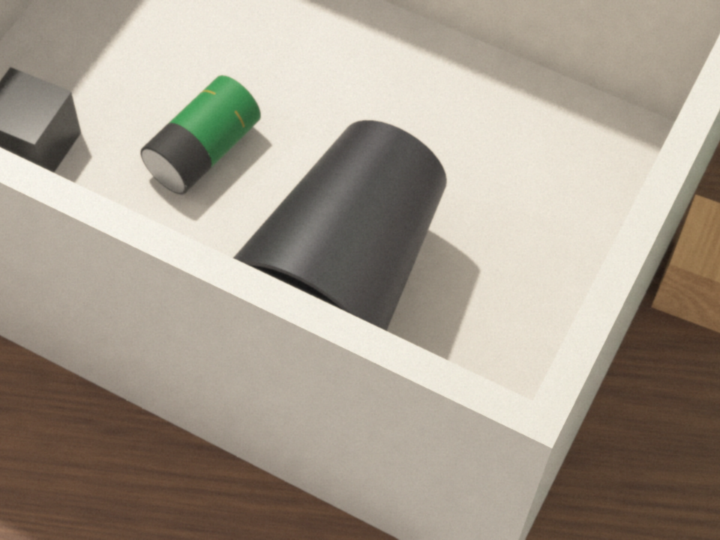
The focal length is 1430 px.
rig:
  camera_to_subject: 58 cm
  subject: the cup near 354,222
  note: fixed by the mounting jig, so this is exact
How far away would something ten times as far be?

That comes to 580 cm.

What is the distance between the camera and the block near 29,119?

It's 64.4 cm away.

